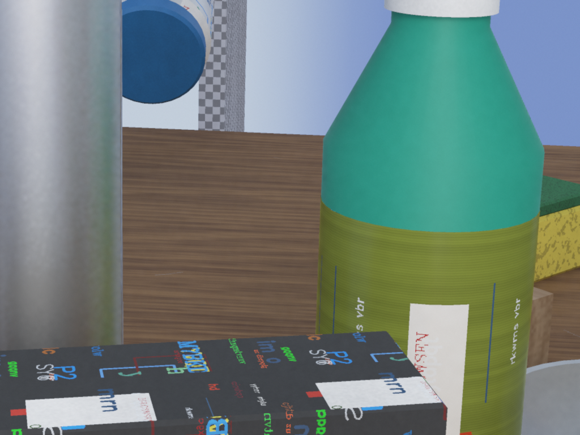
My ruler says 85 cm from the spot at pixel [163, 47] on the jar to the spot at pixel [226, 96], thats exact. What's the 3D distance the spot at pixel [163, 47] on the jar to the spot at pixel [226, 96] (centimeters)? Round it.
85 cm.

